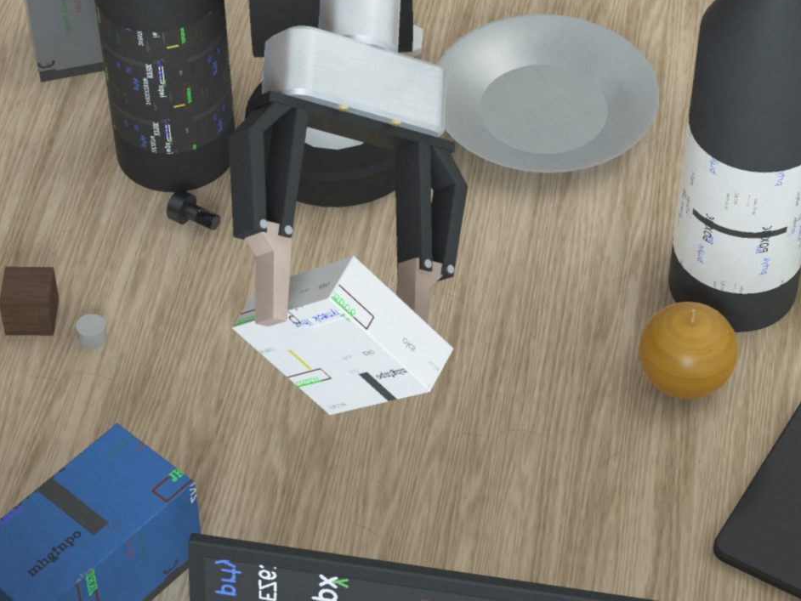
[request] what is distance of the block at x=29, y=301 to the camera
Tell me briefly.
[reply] The camera sees the block at x=29, y=301 at a depth of 1.508 metres.
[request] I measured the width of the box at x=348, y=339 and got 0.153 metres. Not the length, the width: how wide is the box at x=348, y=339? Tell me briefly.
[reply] The true width of the box at x=348, y=339 is 0.153 metres.
